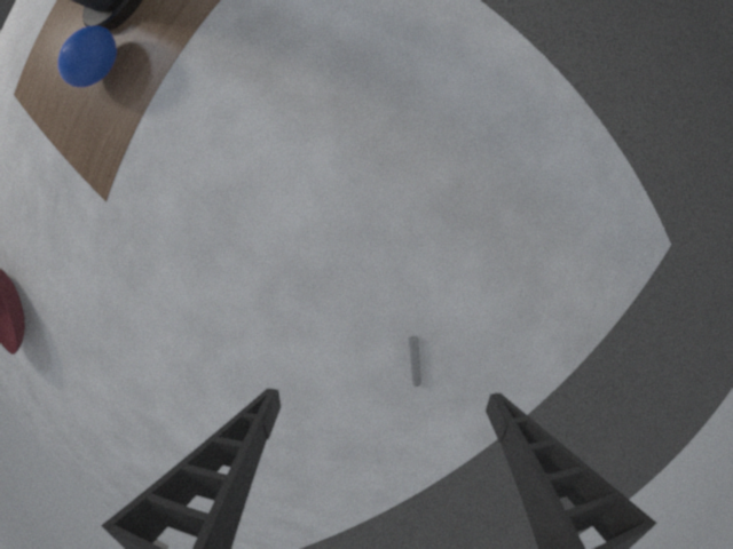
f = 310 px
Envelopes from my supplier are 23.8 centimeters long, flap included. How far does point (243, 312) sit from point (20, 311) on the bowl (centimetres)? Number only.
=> 40.4
